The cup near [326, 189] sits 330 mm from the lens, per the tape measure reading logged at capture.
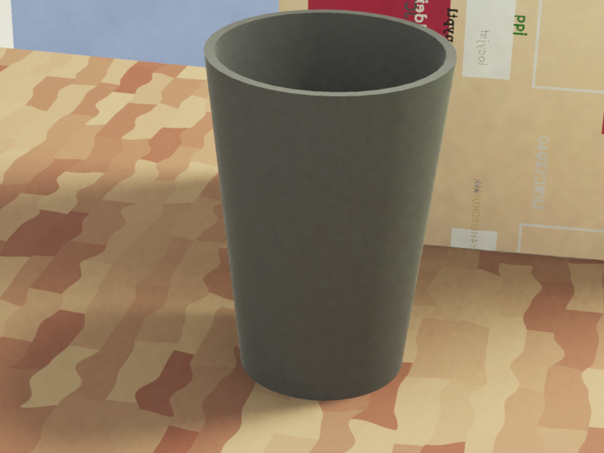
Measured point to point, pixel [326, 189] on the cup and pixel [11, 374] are 90 mm apart.
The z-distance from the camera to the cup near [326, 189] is 330 mm.
